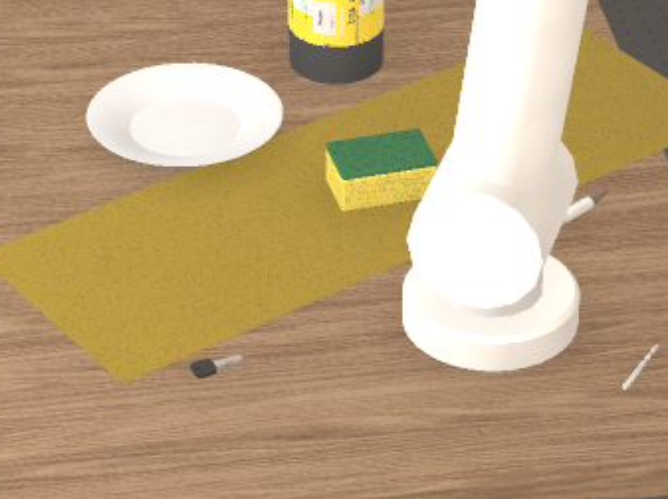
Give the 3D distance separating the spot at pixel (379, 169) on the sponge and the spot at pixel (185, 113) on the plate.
23 centimetres
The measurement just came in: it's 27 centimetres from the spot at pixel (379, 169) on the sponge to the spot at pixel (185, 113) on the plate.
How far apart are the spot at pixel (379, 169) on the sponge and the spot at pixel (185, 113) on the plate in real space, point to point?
27 centimetres
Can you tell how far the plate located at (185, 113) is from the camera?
311 centimetres
